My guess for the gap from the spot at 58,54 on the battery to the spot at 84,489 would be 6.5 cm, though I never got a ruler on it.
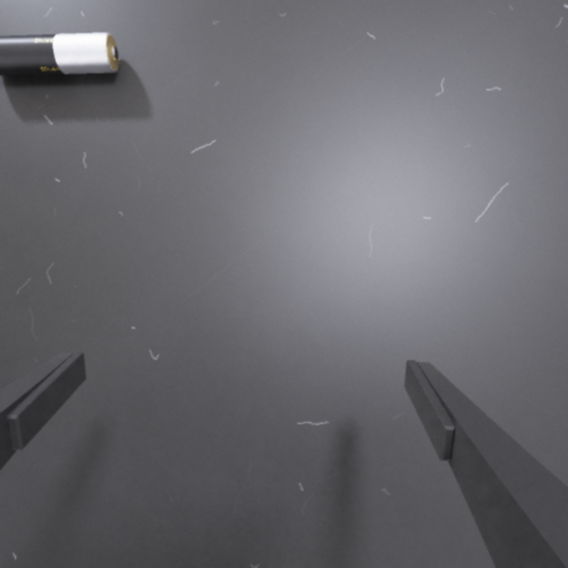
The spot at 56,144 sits 19.4 cm from the camera.
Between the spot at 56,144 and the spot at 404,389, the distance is 16.6 cm.
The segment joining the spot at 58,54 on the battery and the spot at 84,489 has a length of 16.4 cm.
